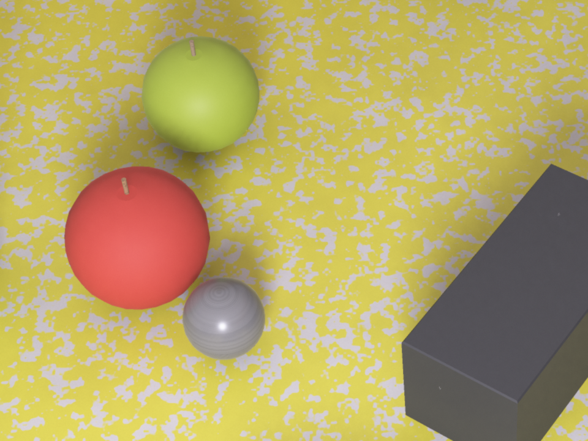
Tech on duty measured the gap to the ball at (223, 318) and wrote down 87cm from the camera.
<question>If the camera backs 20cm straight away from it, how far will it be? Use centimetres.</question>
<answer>107</answer>
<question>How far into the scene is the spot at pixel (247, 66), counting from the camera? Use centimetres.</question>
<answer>97.9</answer>
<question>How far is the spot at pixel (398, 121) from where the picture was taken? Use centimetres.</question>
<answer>100.9</answer>
